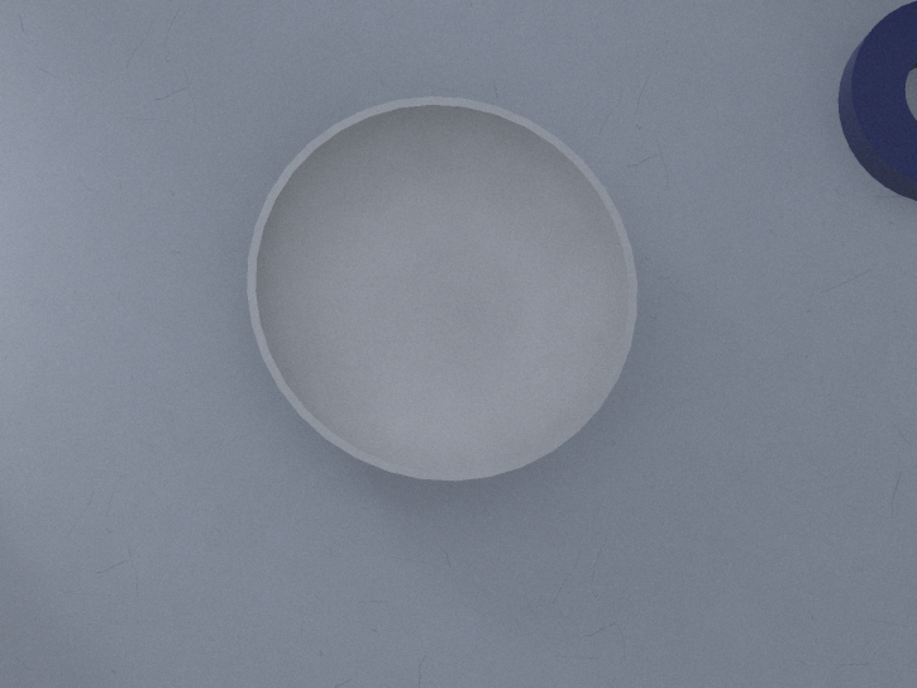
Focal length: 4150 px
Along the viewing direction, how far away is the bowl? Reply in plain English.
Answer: Relative to the camera, the bowl sits at a depth of 1.43 metres.
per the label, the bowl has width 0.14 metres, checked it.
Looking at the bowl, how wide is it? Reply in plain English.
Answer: Edge to edge, the bowl spans 0.14 metres.
